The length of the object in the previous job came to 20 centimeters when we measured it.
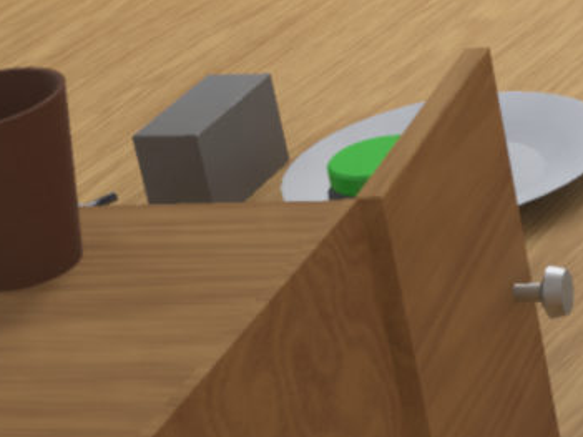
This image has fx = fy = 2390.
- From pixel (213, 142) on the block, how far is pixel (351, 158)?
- about 24.2 centimeters
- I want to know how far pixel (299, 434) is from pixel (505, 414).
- about 23.7 centimeters
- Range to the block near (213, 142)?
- about 176.4 centimeters
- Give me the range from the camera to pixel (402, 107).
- about 186 centimeters
